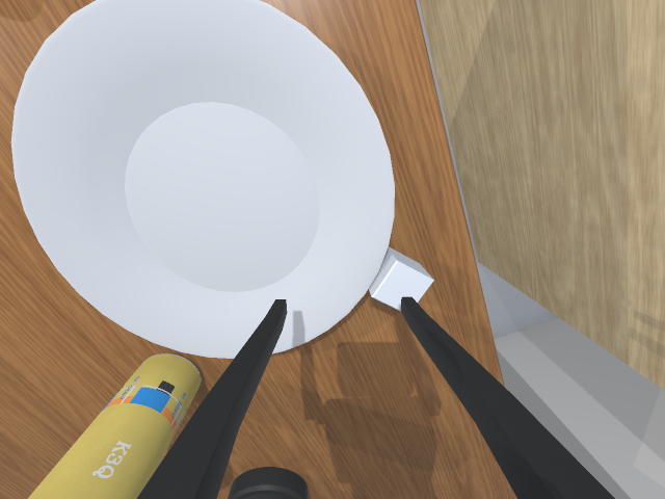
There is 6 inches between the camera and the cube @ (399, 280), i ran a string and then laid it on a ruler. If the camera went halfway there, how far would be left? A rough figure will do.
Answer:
3 inches
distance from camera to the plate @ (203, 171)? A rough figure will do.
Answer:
6 inches
